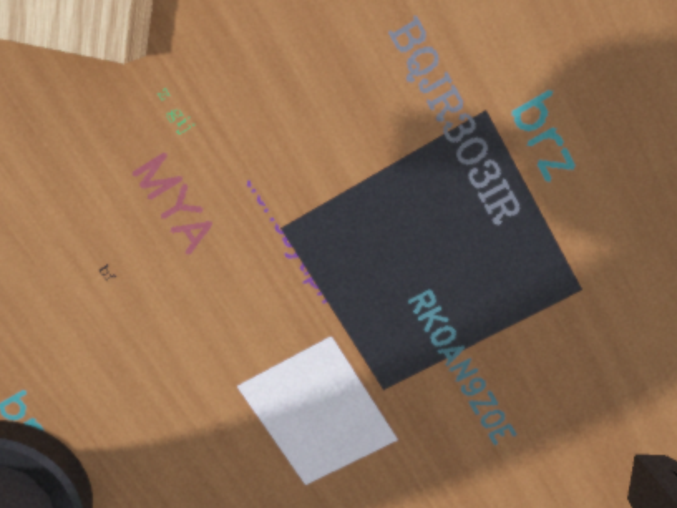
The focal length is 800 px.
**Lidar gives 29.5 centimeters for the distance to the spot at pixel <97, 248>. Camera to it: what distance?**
29.5 centimeters.

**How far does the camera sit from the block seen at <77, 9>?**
The camera is 24 centimeters from the block seen at <77, 9>.

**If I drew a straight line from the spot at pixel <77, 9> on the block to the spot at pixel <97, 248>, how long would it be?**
9.2 centimeters

